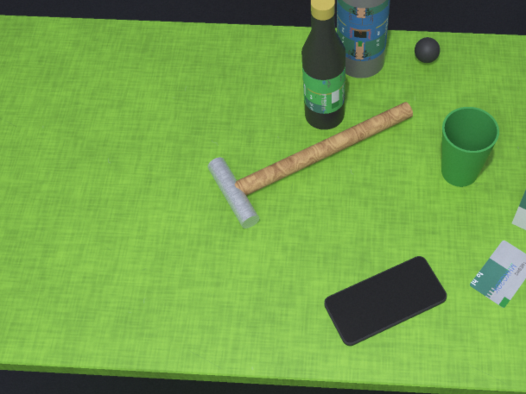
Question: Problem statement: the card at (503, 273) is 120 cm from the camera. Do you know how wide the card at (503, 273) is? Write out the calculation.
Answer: Distance = 120.0 cm (as stated)
Opposite edges: (486, 261), (520, 285)
Size in the image = sqrt((520 - 486)^2 + (285 - 261)^2) = 42 px
Focal length ≈ 770 px
Physical size = distance * size in the image / focal length = 120.0 * 42 / 770 = 6.5 cm
